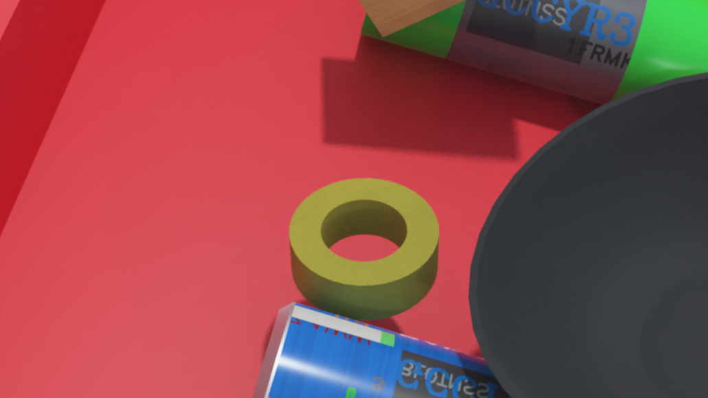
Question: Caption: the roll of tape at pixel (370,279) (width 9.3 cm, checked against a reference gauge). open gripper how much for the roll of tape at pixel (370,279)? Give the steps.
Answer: Real span ≈ 9.3 cm (from the question)
No estimate is needed, so the answer is 9.3 cm.
